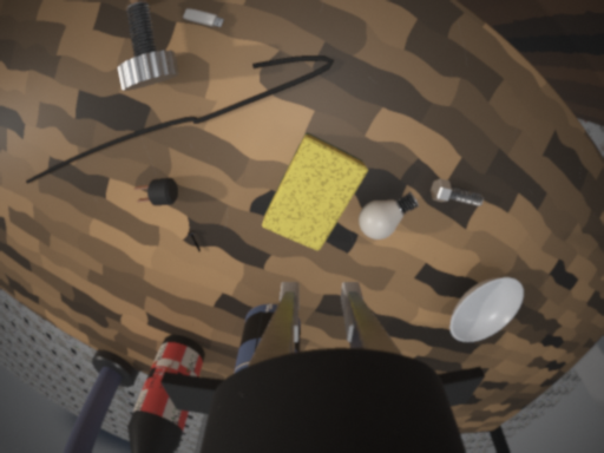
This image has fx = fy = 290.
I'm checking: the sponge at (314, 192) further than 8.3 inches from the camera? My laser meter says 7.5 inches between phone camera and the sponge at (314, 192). Nope
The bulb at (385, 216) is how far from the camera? 7.6 inches
